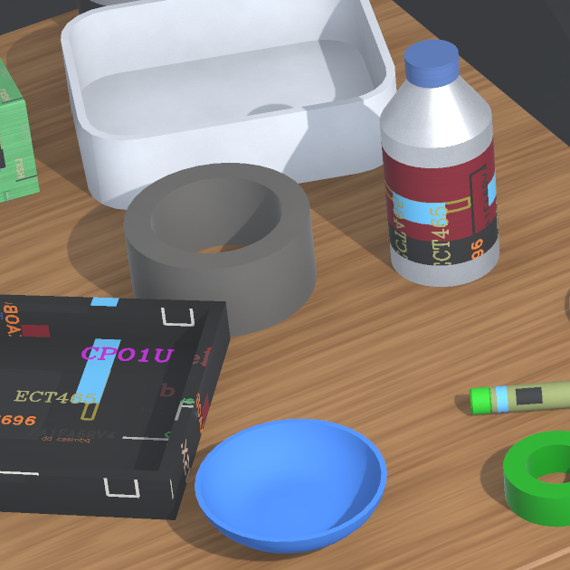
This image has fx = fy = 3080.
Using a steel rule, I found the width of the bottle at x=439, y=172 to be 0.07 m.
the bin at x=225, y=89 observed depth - 2.21 m
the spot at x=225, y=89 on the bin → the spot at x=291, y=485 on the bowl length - 0.46 m
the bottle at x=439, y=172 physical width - 0.07 m
